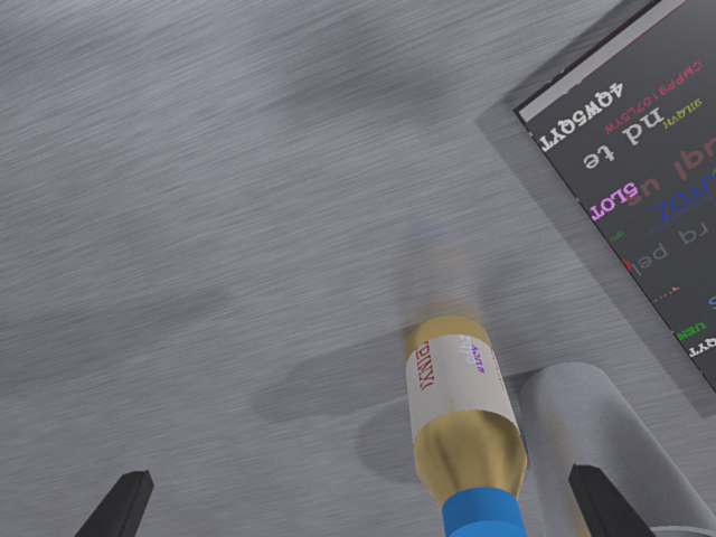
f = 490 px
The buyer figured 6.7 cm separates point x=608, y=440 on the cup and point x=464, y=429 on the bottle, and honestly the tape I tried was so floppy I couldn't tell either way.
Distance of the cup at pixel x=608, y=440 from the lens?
roughly 22.4 cm
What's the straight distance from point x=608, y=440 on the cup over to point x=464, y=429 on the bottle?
roughly 7.8 cm
